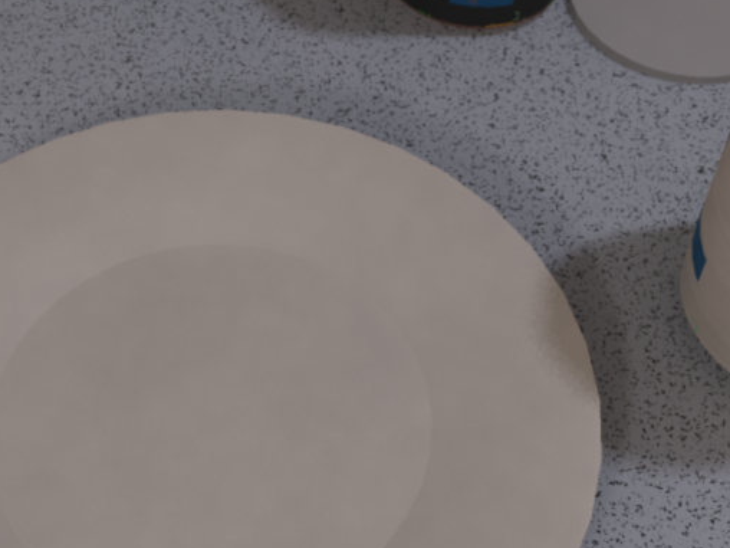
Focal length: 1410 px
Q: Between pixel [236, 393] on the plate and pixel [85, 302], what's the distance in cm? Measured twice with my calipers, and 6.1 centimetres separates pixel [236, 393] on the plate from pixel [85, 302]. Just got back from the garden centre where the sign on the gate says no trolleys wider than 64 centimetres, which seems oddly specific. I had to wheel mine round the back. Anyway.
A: 6.1 centimetres.
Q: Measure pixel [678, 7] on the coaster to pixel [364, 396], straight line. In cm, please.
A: 22.3 centimetres.
